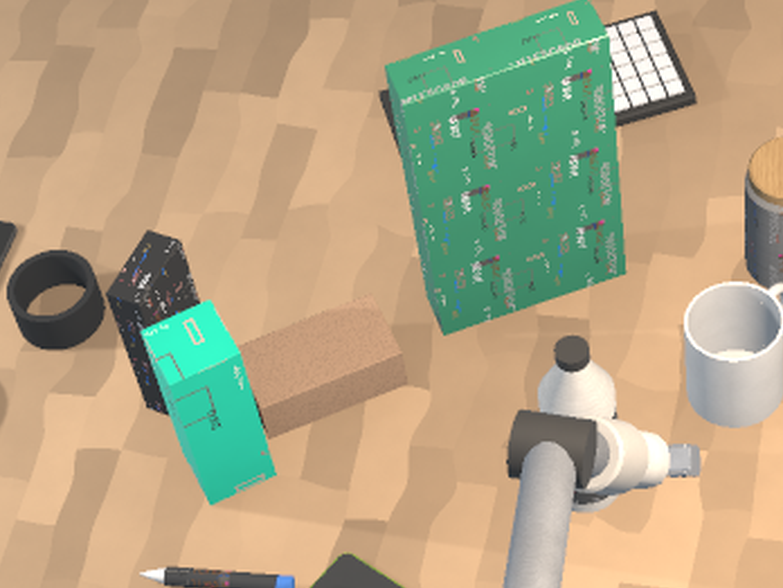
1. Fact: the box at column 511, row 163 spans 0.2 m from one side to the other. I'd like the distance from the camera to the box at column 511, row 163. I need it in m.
2.22
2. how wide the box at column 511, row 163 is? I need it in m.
0.2
